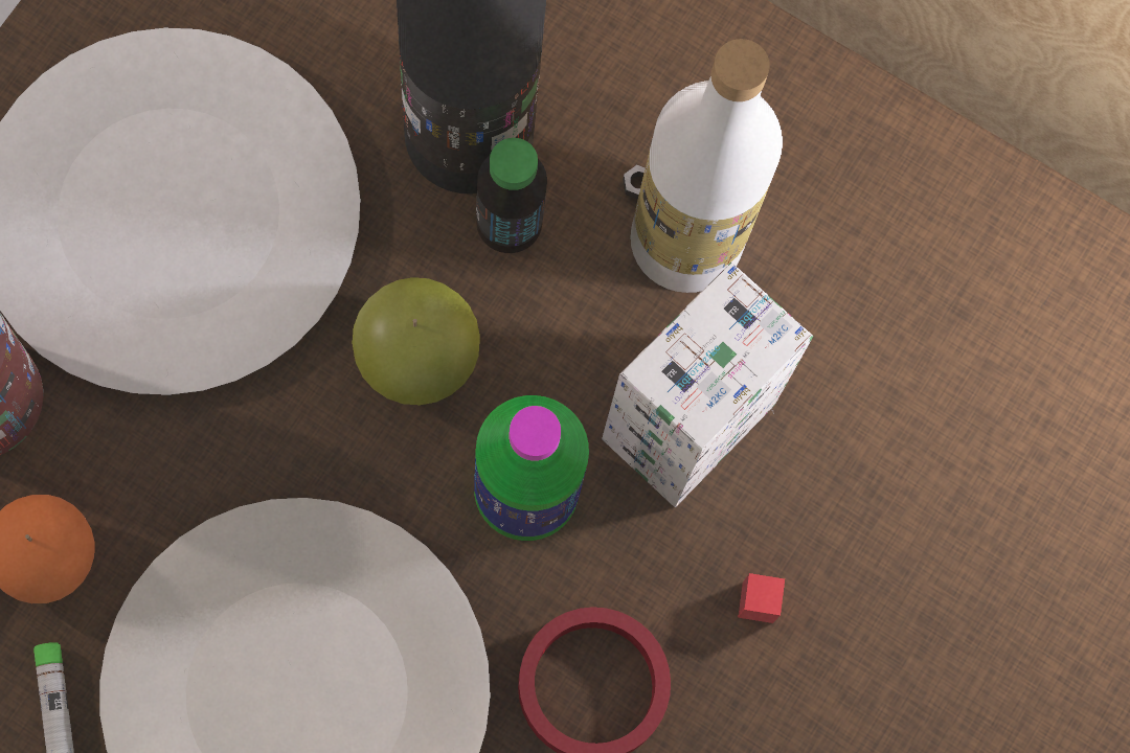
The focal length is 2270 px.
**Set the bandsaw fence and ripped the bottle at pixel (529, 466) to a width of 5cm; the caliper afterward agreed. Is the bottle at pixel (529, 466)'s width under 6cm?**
yep

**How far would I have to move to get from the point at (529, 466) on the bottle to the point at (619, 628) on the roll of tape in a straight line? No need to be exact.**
about 12cm

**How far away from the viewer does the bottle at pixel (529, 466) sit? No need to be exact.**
about 103cm

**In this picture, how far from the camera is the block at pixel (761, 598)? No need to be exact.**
about 109cm

